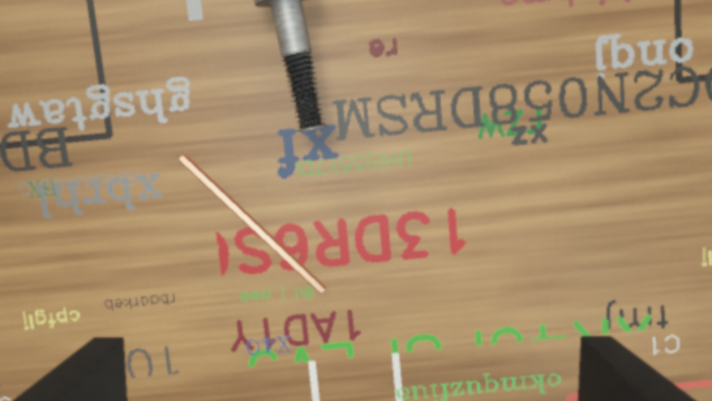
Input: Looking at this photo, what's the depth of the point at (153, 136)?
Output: Around 204 mm
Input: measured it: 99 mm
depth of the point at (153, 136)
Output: 99 mm
